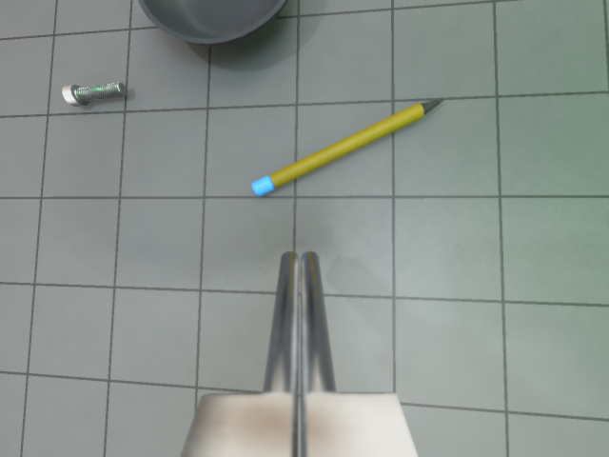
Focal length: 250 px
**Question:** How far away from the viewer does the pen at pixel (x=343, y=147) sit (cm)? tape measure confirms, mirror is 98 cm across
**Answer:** 14.4 cm, roughly.

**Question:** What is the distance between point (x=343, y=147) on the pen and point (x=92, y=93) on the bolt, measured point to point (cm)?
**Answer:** 16.8 cm

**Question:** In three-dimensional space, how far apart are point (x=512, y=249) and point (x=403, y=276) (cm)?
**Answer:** My estimate is 6.1 cm.

